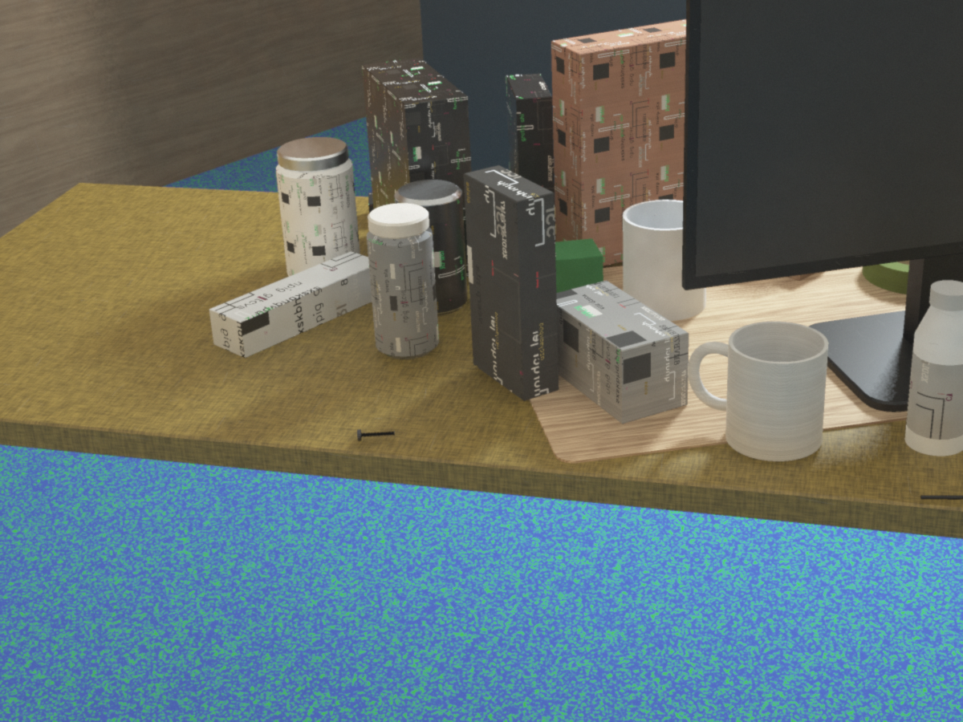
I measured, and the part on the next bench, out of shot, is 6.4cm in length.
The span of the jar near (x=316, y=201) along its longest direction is 12.9cm.
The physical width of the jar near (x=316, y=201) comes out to 7.7cm.
